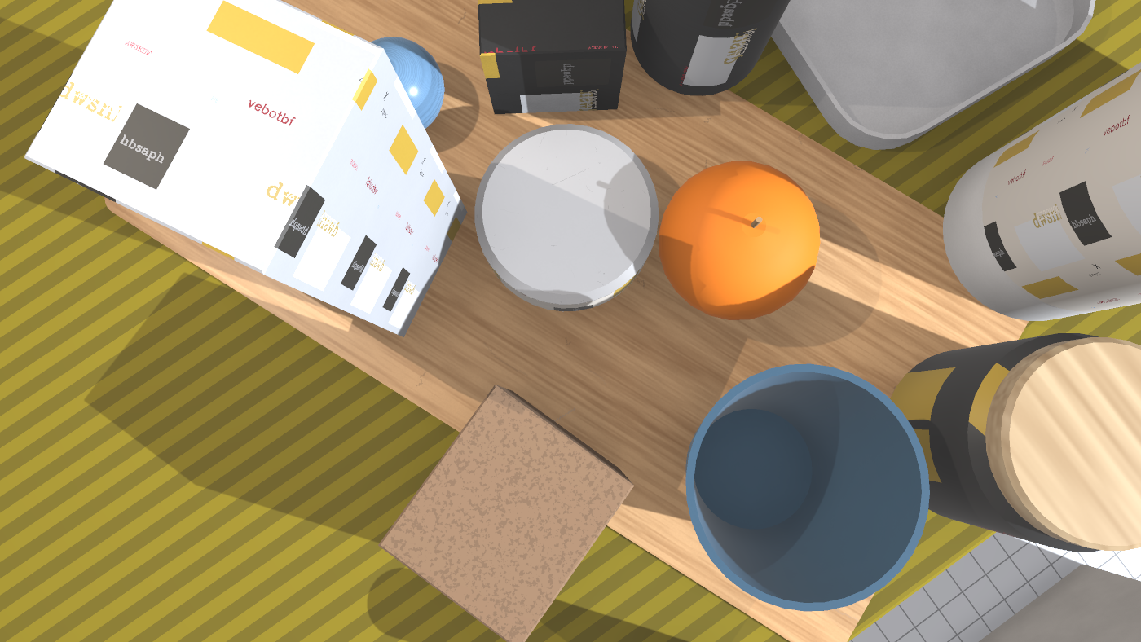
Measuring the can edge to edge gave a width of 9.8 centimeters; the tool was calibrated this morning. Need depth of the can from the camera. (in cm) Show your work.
Physical size = 9.8 cm (as stated)
Edge pixels: (483, 175), (646, 257)
Size in pixels = sqrt((646 - 483)**2 + (257 - 175)**2) = 182 px
Focal length ~ 840 px
Distance from the camera = focal length * physical size / size in pixels = 840 * 9.8 / 182 = 45.2 cm
